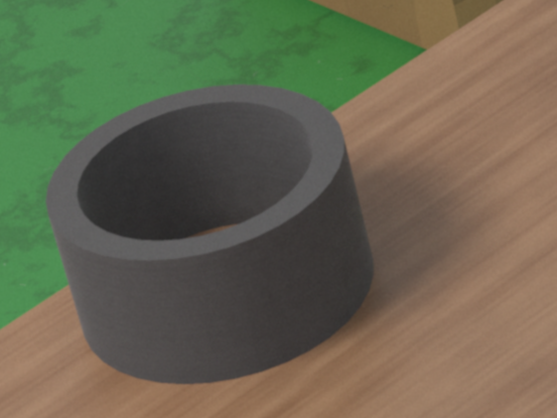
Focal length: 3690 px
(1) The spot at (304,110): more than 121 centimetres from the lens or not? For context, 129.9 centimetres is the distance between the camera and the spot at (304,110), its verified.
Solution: yes
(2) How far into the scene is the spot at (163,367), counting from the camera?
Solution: 126.9 centimetres
